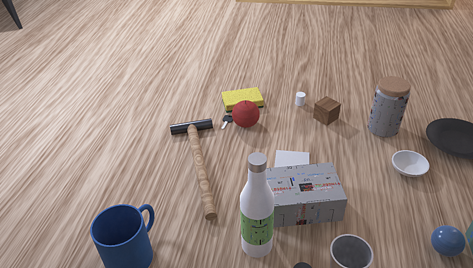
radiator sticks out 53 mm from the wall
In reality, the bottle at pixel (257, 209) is 58 mm wide.
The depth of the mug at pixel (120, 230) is 762 mm.
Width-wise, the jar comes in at 75 mm.
